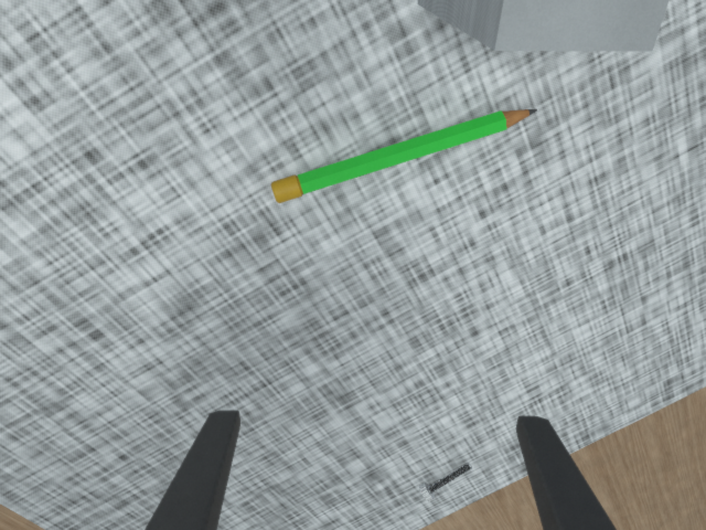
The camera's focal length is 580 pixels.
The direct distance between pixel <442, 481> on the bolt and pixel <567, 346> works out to 12.8 centimeters.
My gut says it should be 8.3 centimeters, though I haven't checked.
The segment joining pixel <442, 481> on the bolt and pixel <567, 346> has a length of 12.8 centimeters.
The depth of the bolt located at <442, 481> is 40.3 centimeters.
